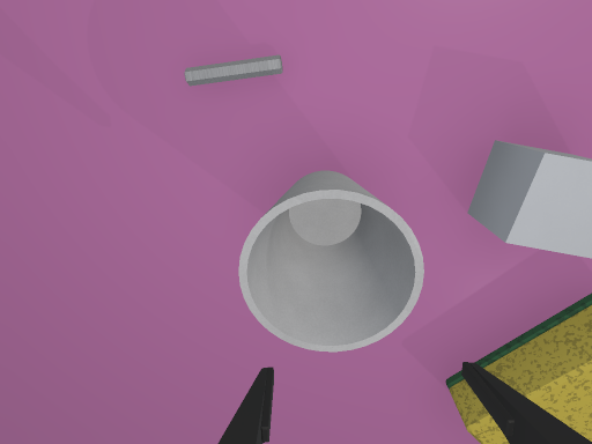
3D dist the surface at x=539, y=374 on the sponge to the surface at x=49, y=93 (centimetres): 31
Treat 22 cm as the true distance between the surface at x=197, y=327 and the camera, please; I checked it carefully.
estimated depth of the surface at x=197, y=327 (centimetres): 22
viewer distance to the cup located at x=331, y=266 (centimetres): 17
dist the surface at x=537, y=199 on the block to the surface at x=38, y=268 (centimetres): 27
